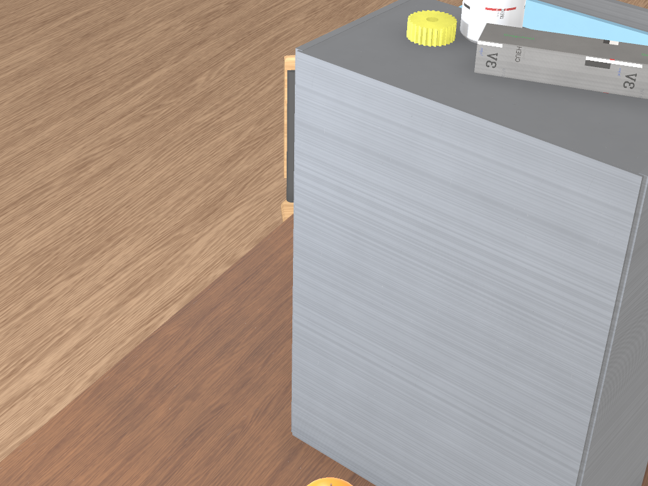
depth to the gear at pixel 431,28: 45 inches
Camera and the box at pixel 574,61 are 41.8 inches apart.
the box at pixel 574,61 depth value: 41.8 inches
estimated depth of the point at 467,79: 42.8 inches
